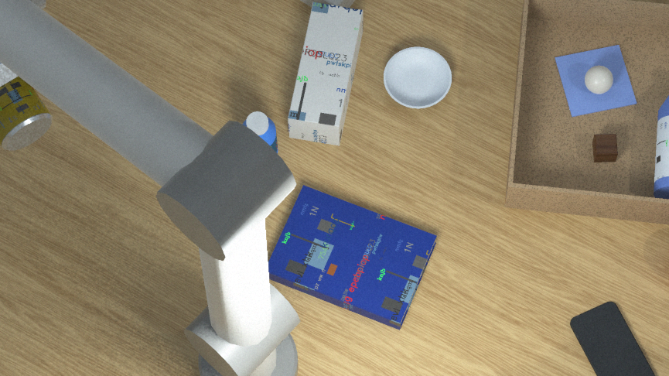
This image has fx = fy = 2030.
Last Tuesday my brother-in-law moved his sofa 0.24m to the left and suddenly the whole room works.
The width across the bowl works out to 0.1m.
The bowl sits 2.88m from the camera.
